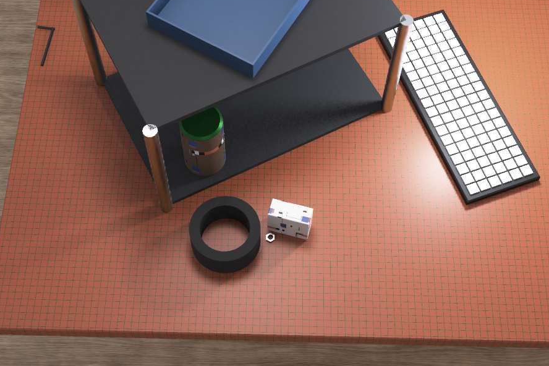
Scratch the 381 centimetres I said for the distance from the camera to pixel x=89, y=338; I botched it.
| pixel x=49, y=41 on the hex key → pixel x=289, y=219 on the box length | 55 centimetres |
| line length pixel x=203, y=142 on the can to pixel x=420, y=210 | 36 centimetres |
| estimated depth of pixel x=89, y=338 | 203 centimetres |
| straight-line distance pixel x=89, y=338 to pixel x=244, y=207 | 83 centimetres |
